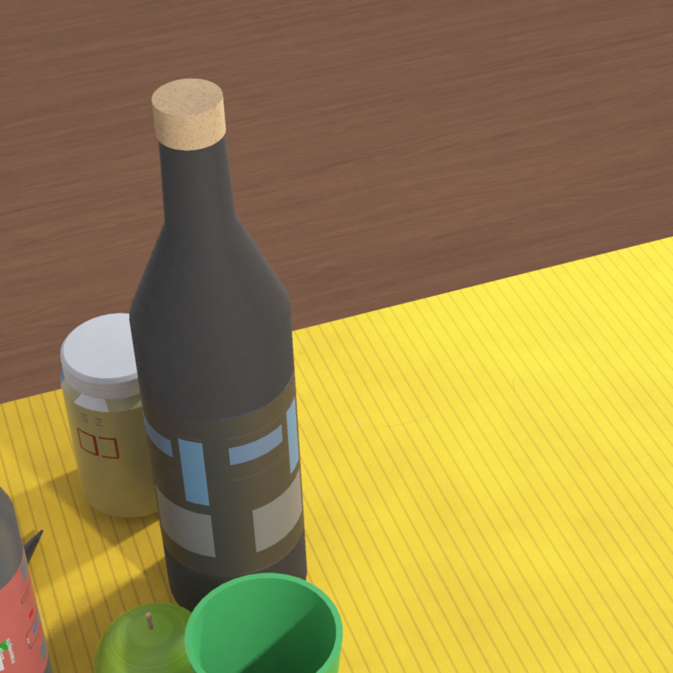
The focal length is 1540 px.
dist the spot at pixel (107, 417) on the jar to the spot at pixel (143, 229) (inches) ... 55
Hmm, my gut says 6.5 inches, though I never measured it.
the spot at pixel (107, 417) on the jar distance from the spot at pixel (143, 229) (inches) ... 55
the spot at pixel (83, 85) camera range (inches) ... 98.7
